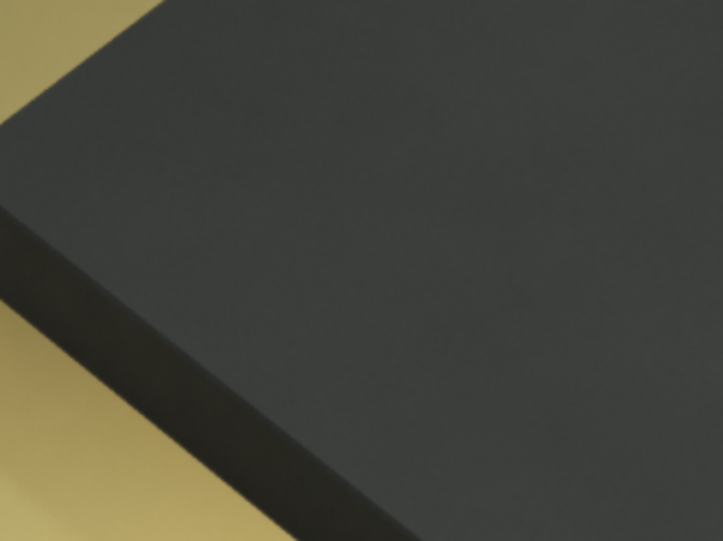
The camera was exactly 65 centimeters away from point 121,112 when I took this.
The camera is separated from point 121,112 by 65 centimeters.
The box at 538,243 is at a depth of 62.7 centimeters.
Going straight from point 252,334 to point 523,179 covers 7.5 centimeters.
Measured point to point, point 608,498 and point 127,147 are 14.3 centimeters apart.
